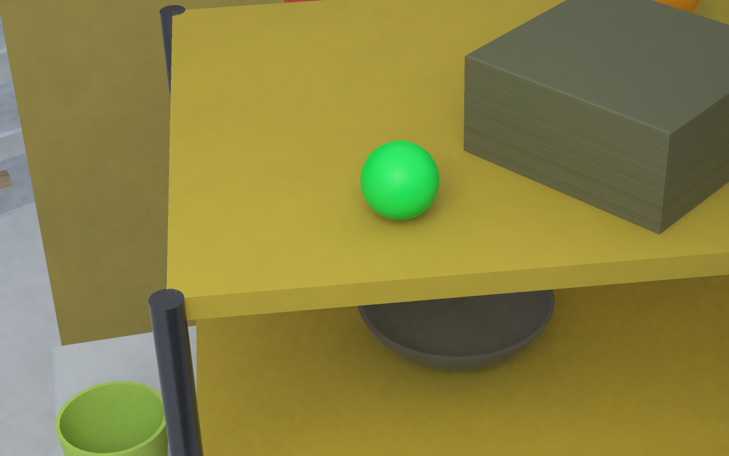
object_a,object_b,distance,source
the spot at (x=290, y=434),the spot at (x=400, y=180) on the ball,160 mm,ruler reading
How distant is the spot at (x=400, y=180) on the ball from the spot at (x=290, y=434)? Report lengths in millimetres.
160 mm

